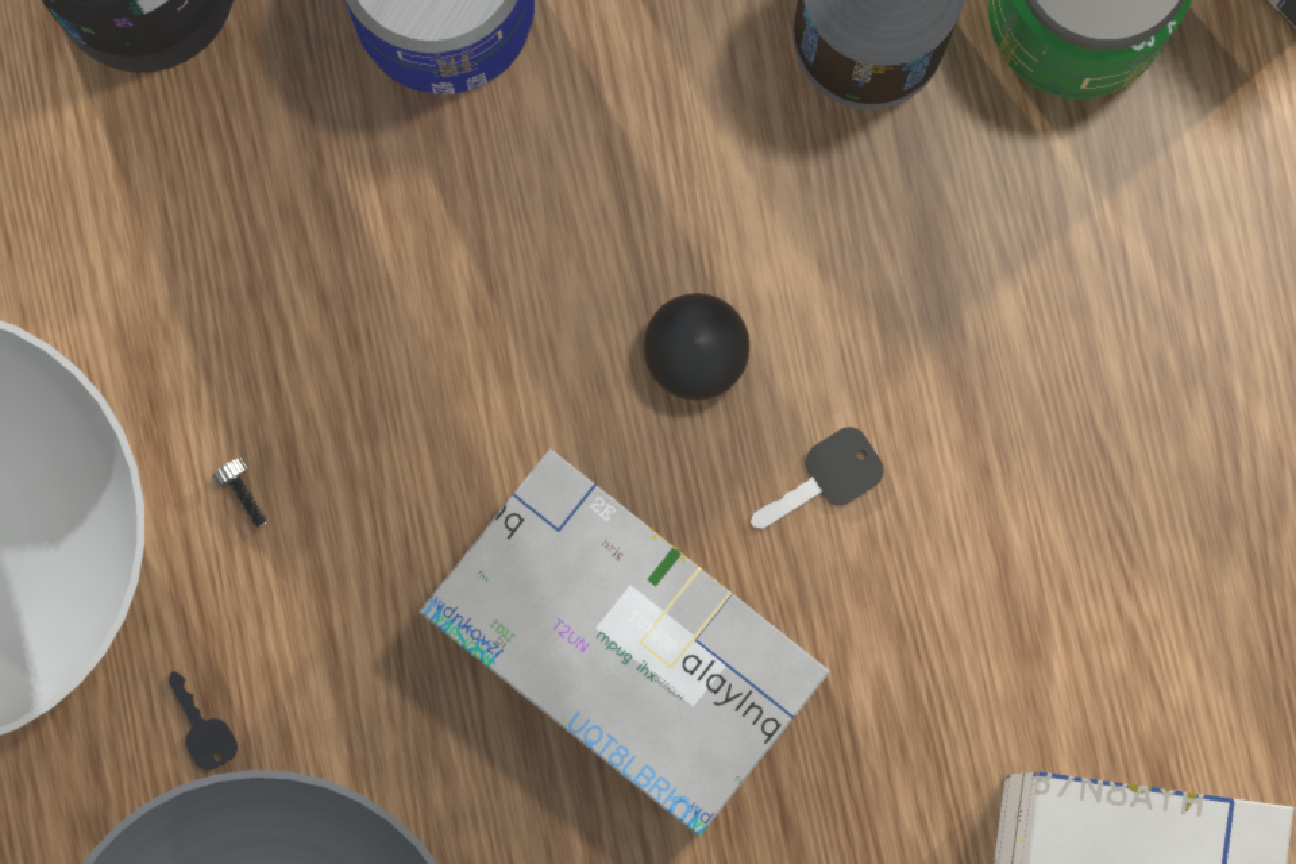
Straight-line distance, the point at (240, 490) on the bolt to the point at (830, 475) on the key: 0.24 meters.
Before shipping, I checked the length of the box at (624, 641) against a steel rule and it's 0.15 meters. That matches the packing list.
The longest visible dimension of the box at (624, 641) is 0.15 meters.
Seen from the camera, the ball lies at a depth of 1.93 meters.
